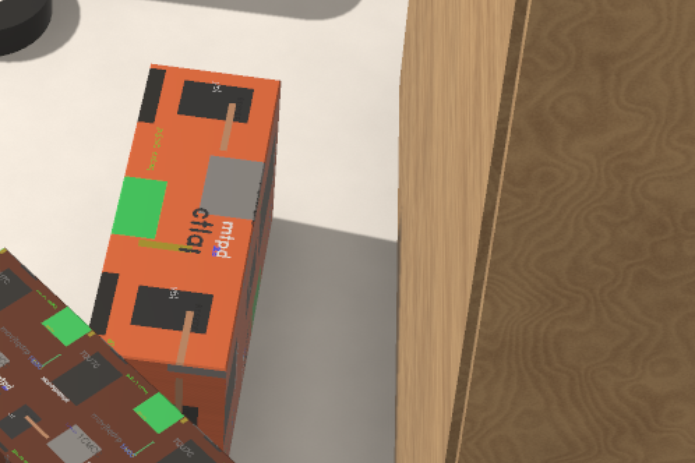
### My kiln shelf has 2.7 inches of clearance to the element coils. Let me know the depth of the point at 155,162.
It's about 47 inches away.

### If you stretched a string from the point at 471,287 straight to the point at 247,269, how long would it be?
14 inches or so.

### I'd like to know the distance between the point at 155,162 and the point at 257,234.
approx 2 inches

